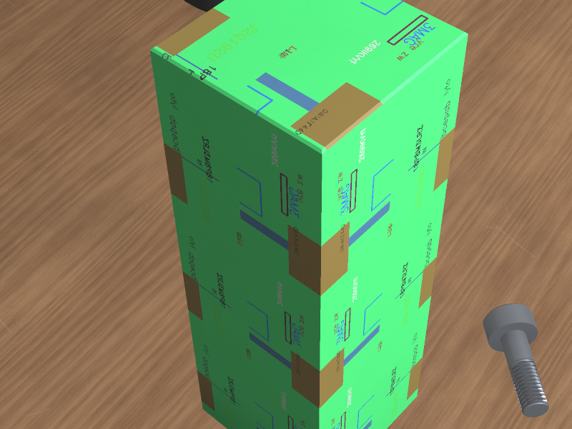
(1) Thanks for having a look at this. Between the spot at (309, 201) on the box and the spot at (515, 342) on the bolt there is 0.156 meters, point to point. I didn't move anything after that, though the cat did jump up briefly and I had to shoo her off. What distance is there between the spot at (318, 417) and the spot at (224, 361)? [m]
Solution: 0.039
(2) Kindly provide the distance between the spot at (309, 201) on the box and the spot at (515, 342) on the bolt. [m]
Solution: 0.156
